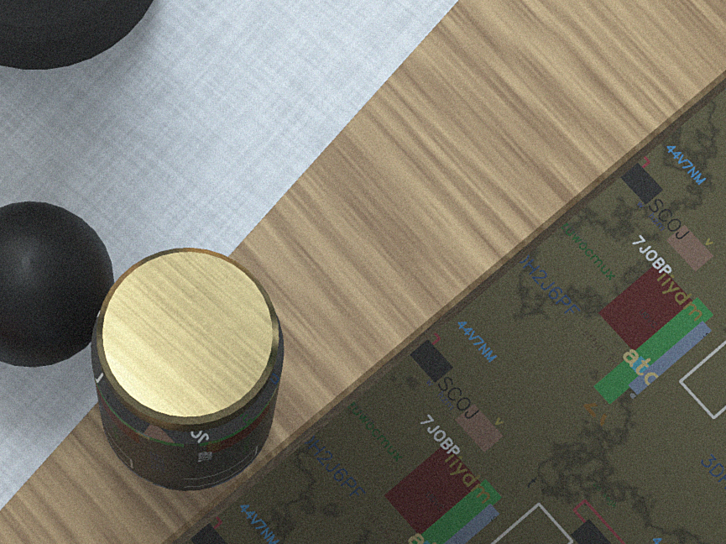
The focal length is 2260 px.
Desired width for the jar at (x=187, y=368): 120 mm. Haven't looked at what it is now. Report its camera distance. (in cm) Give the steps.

True size ≈ 5.9 cm
Endpoints: (91, 355), (279, 382)
Size in pixels = √((279 − 91)² + (382 − 355)²) = 190 px
Distance from the camera = focal length × true size / size in pixels = 2260 × 5.9 / 190 = 70.2 cm
